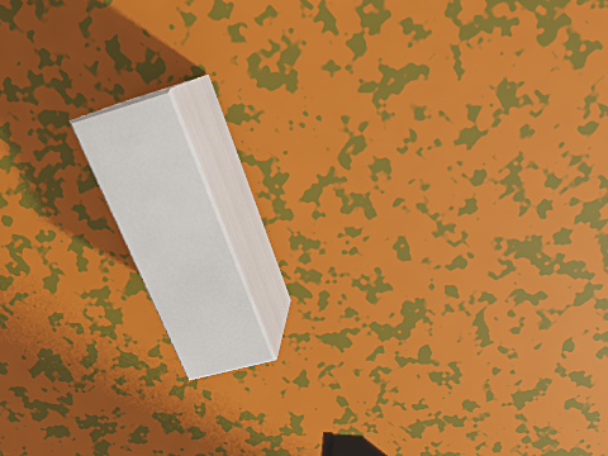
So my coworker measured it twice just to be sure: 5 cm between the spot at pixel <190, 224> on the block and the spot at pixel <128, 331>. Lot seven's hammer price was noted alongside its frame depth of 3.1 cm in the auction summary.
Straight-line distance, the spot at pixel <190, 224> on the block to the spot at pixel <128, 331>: 5 cm.
